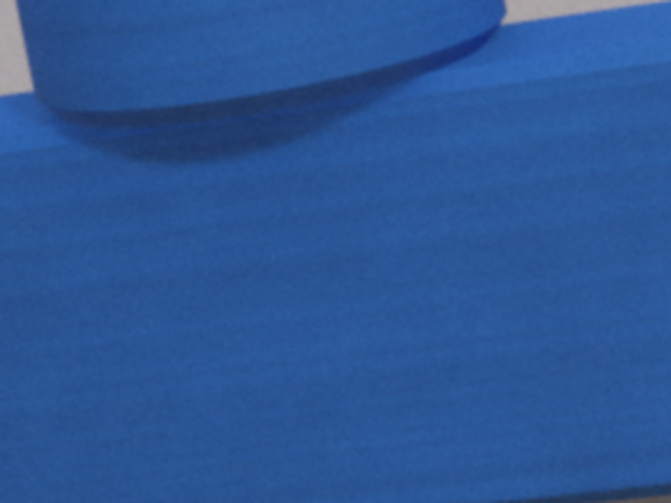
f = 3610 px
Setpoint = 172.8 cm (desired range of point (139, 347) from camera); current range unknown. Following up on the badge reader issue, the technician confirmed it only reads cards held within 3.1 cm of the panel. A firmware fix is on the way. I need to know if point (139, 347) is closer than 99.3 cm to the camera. Yes.
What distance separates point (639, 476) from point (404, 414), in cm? ~3.1 cm.
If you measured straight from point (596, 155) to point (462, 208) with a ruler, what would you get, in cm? ~1.9 cm.
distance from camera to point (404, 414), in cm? ~46.4 cm.
